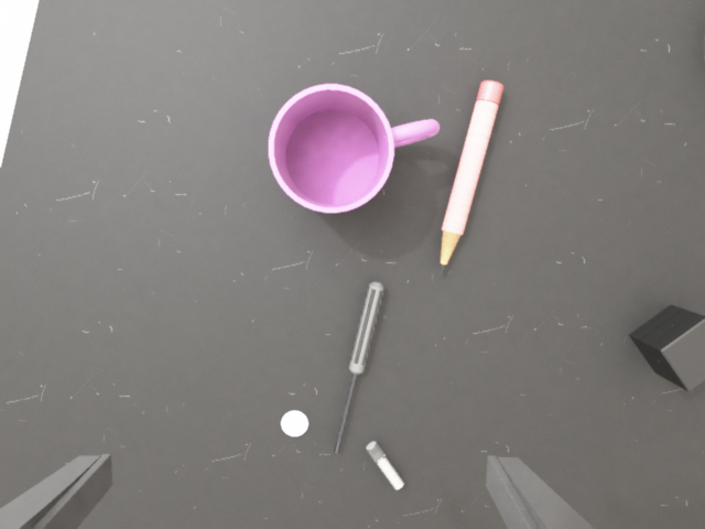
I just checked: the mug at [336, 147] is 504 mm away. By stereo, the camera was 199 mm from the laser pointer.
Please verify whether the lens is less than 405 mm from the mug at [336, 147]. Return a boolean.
False
